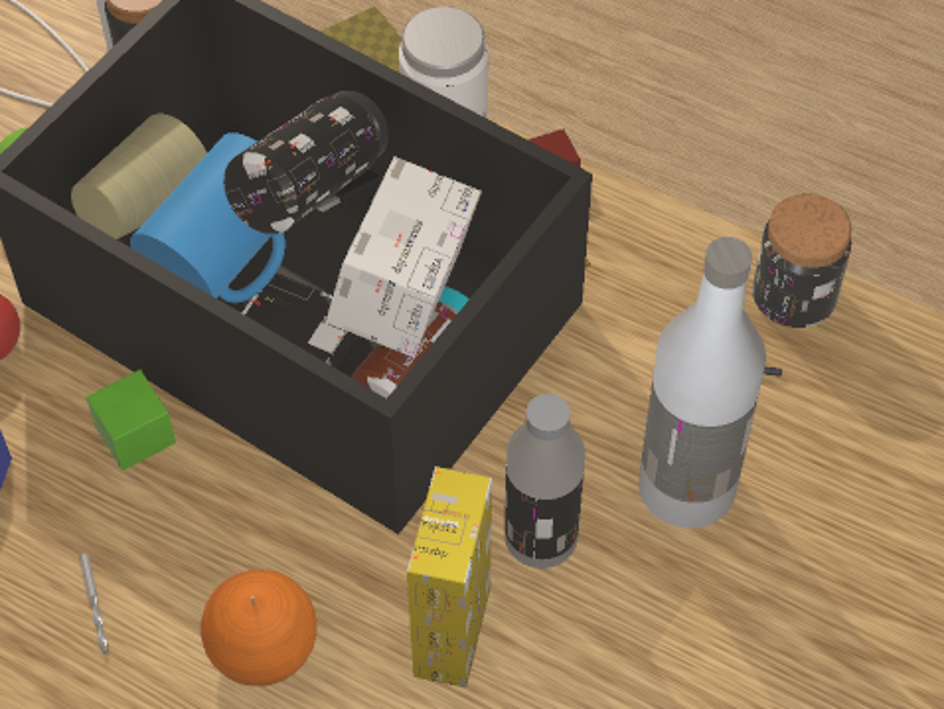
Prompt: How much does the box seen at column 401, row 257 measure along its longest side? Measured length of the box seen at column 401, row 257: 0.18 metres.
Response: 0.18 metres

